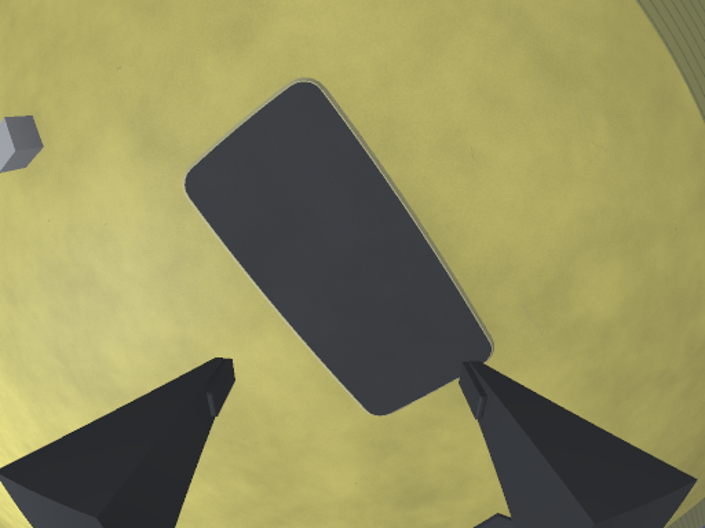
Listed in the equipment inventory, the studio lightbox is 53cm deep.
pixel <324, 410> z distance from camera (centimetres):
18.7
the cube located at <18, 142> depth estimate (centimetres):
12.5
